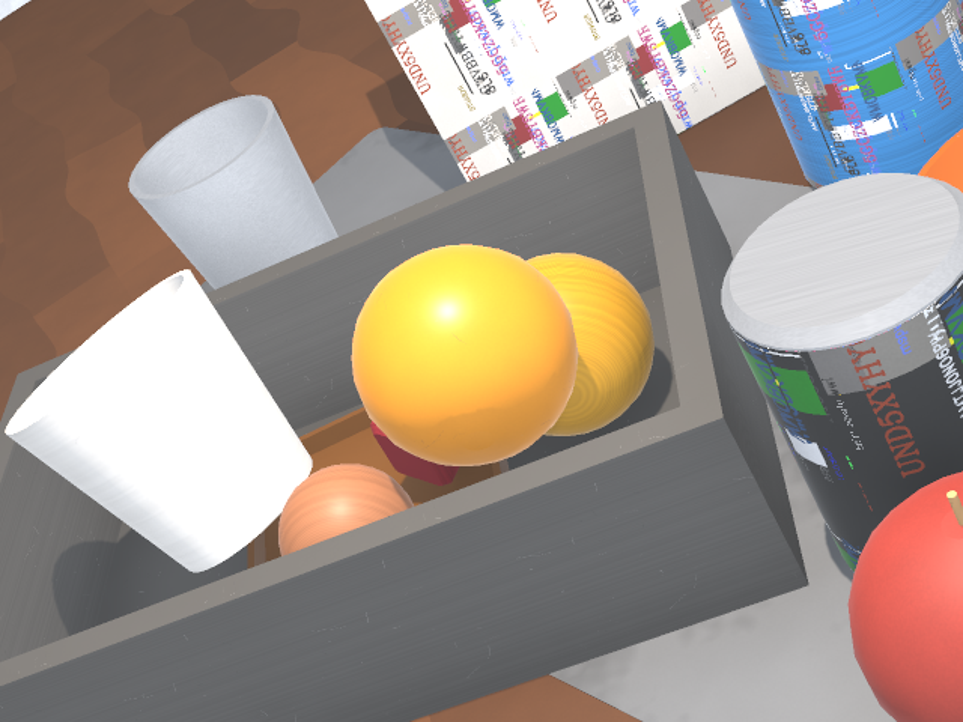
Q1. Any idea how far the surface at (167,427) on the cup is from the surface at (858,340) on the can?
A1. 0.246 metres.

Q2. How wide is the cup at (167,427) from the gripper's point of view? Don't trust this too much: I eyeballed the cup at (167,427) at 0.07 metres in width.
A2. 0.072 metres.

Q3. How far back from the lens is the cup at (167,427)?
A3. 0.578 metres.

